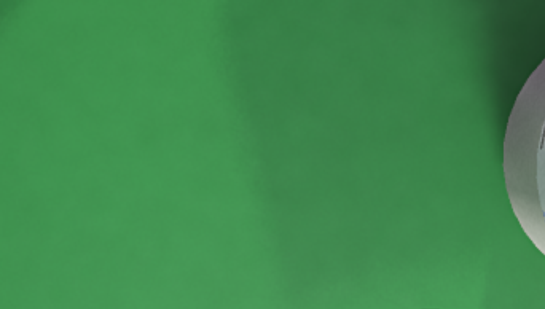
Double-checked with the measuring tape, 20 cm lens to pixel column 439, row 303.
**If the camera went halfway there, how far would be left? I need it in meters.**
It works out to 0.1 meters.

